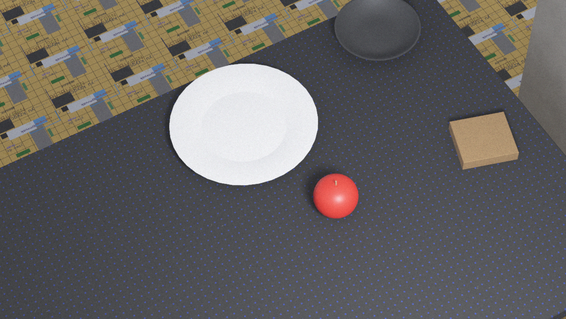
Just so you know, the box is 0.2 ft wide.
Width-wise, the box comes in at 0.2 ft.
